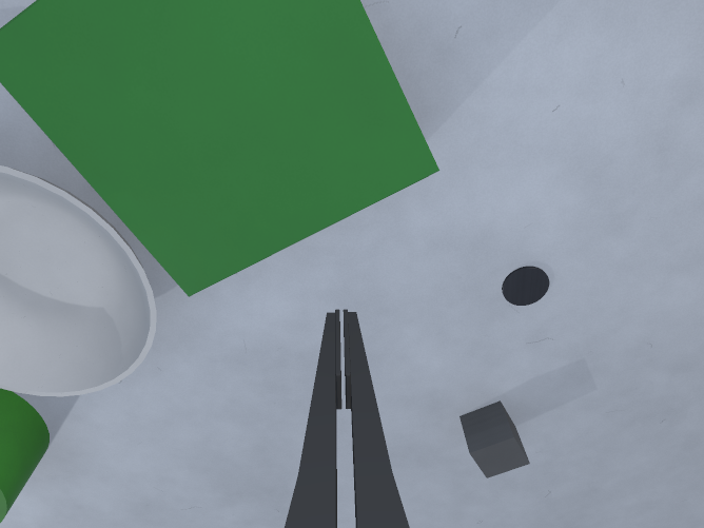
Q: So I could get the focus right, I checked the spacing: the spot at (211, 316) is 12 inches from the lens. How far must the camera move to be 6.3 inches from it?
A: That would be 5.7 inches.
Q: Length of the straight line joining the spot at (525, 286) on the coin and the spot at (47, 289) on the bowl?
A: Straight line: 11.6 inches.
